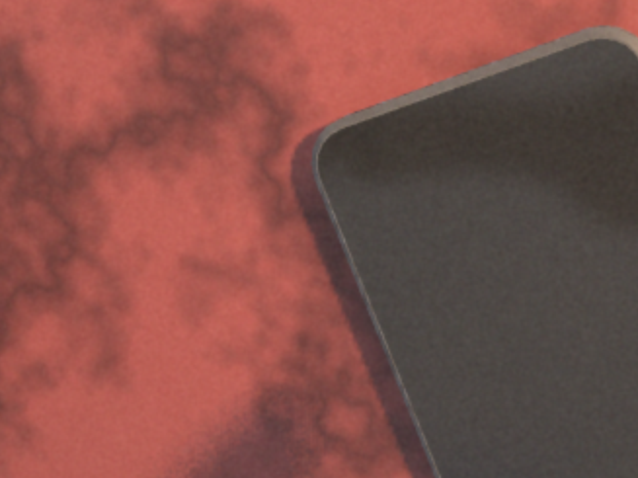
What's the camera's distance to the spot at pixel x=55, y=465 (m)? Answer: 0.272 m.
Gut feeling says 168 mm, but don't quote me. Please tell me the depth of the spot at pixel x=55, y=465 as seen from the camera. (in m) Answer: 0.272 m.
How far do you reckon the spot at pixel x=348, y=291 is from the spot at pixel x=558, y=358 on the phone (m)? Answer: 0.051 m.
